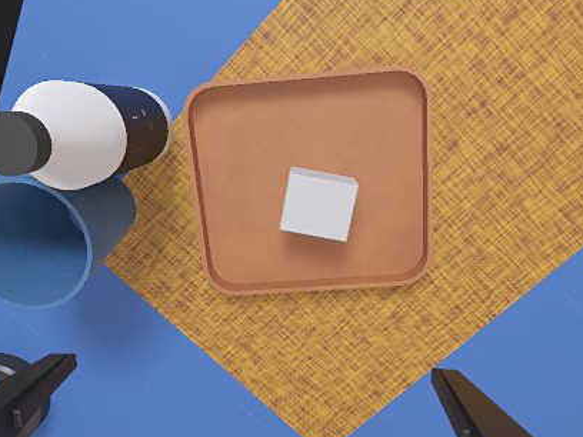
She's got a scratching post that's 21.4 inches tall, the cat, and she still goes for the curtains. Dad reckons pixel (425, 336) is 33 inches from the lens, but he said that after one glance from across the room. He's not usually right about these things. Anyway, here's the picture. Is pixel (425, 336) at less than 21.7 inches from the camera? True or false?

true

